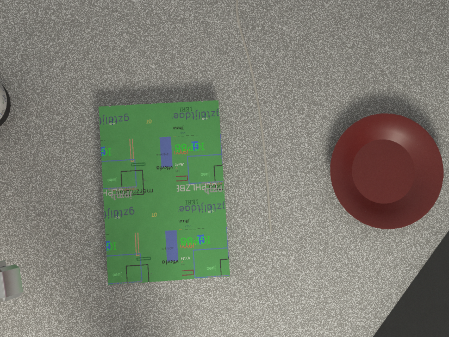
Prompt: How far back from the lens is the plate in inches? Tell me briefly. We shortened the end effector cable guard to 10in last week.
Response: Somewhere near 46.3in.

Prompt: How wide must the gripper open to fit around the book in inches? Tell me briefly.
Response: Close to 6.4in.

